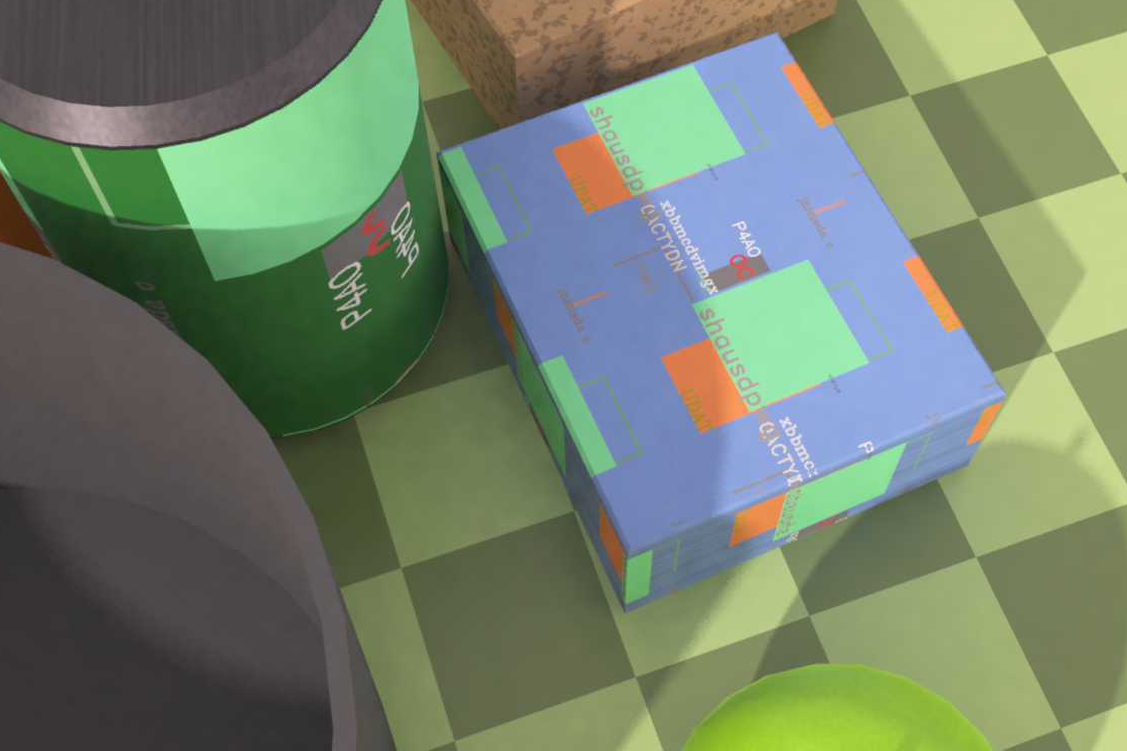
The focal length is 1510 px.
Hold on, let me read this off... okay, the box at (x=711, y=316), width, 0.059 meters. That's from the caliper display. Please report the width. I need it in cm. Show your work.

Physical size ≈ 5.9 cm (your figure)
Answer: 5.9 cm
